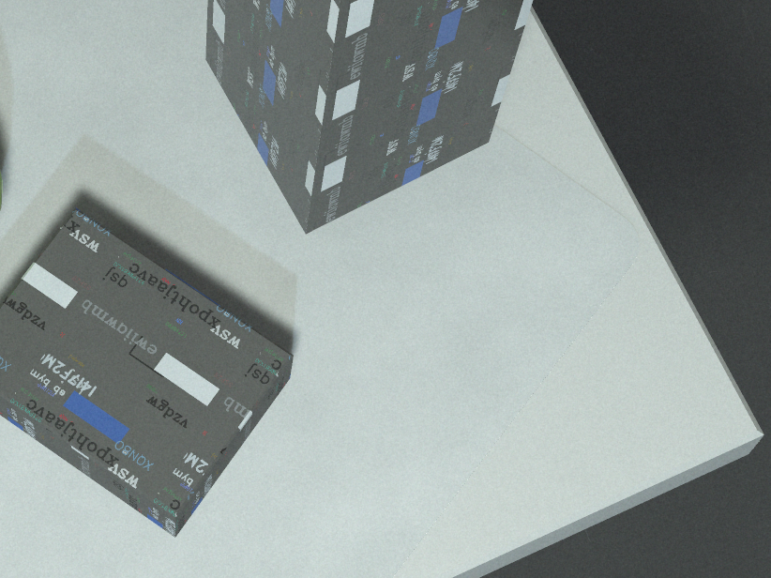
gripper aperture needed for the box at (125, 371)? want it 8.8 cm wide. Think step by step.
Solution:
Distance ≈ 86.2 cm
Endpoints: (12, 290), (238, 449)
Apparent size = √((238 − 12)² + (449 − 290)²) = 276 px
Focal length ≈ 2730 px
Actual size = distance × apparent size / focal length = 86.2 × 276 / 2730 = 8.7 cm
